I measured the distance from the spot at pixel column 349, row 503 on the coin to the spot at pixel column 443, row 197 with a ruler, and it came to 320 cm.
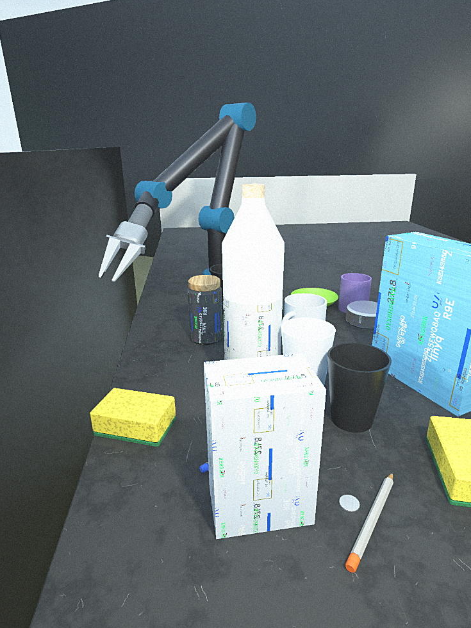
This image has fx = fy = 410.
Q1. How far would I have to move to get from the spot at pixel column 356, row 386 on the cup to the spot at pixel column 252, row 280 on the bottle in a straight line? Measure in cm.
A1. The straight-line distance between the spot at pixel column 356, row 386 on the cup and the spot at pixel column 252, row 280 on the bottle is 17.6 cm.

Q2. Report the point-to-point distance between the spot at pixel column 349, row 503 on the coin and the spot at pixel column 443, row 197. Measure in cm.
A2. In the real scene, the spot at pixel column 349, row 503 on the coin and the spot at pixel column 443, row 197 are separated by 320 cm, point to point.

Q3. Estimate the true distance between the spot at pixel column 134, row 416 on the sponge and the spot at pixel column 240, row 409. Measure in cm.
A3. A straight line from the spot at pixel column 134, row 416 on the sponge to the spot at pixel column 240, row 409 would be 21 cm long.

